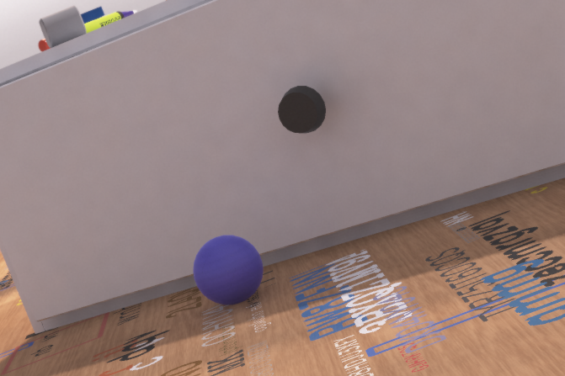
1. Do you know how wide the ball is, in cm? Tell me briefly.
3.9 cm or so.
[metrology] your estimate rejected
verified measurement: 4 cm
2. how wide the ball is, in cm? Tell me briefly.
4 cm
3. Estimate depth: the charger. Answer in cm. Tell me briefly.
102.6 cm.
